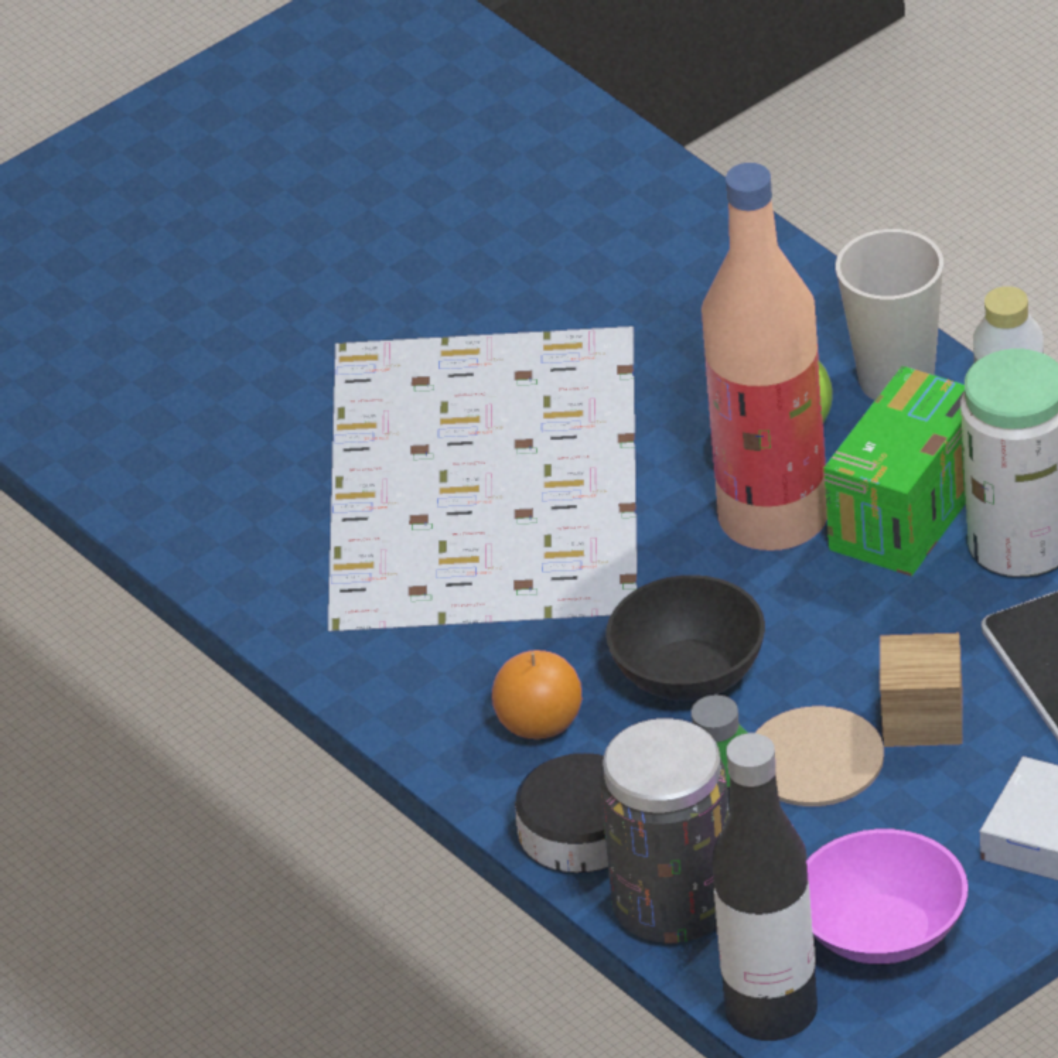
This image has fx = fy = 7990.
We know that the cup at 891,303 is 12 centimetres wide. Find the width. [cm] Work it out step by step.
True span = 12.0 cm, as given
Answer: 12.0 cm
